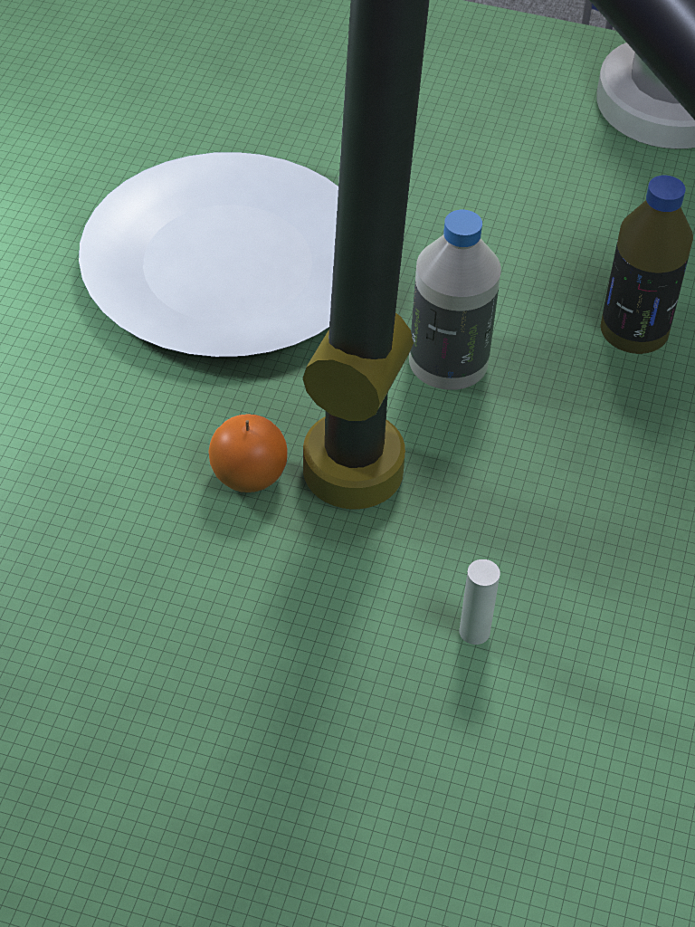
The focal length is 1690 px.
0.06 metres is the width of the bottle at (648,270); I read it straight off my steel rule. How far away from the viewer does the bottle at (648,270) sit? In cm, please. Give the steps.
Actual size = 6.0 cm (given)
Edges: (614, 255), (684, 272)
Size in pixels = √((684 - 614)² + (272 - 255)²) = 72 px
Distance from the camera = focal length · actual size / size in pixels = 1690 · 6.0 / 72 = 140.8 cm
